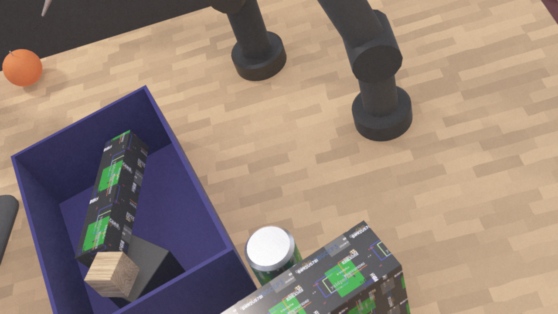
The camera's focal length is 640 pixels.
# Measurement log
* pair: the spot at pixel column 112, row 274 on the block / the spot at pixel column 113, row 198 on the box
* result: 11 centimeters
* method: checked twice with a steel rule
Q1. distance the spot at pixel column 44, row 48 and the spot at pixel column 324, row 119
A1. Roughly 77.9 centimeters

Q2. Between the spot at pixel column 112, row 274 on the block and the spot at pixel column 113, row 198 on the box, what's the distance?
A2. 11 centimeters

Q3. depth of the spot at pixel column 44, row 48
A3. Roughly 140.2 centimeters

